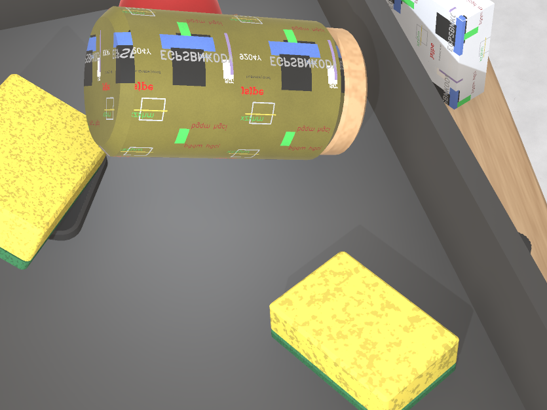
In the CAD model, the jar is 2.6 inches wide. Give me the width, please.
2.6 inches

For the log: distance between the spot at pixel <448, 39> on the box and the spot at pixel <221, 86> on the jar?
5.3 inches

